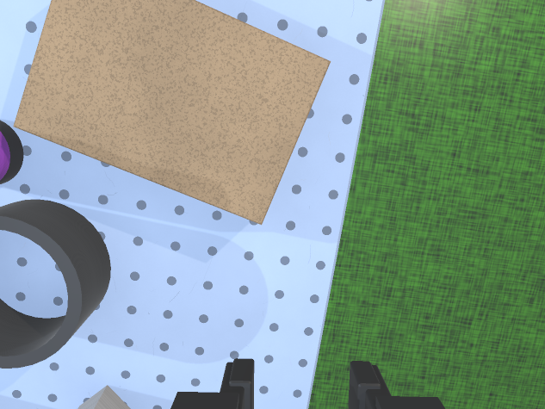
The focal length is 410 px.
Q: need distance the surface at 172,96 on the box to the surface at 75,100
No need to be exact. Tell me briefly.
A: About 2 in.
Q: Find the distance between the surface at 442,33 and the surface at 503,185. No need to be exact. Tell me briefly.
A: My estimate is 14 in.
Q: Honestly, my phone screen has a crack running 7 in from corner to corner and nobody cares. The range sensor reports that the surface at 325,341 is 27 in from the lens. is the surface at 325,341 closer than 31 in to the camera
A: yes
